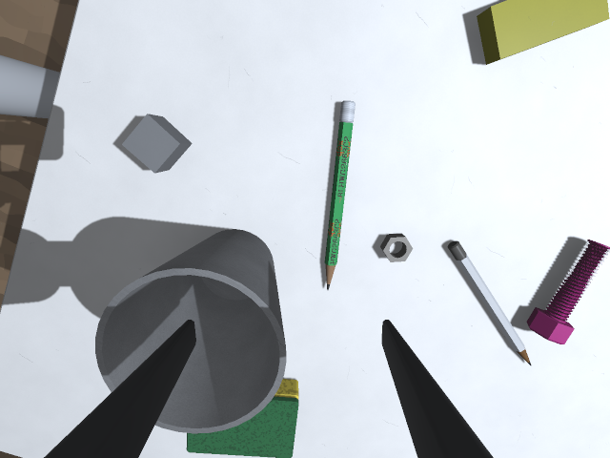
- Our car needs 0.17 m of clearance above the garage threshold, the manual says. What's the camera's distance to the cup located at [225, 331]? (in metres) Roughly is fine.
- approx. 0.23 m
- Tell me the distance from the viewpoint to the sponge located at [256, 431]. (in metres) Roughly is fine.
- approx. 0.26 m
